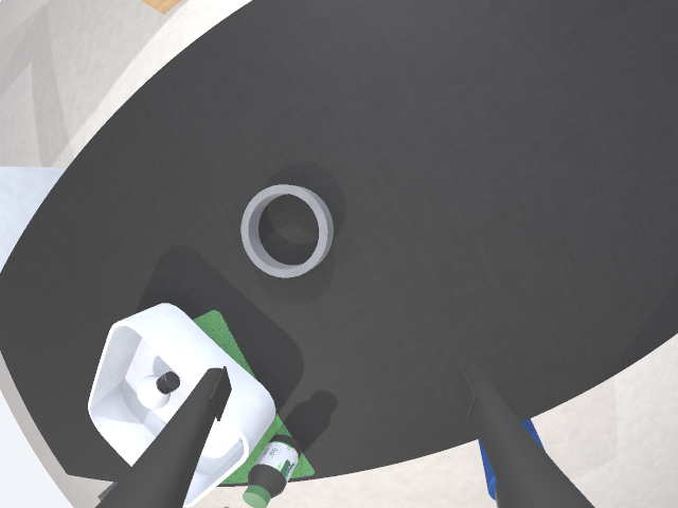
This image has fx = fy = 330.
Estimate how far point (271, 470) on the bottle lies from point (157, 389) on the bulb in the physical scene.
Around 188 millimeters
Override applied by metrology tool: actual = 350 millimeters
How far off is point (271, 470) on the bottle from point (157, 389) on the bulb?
350 millimeters
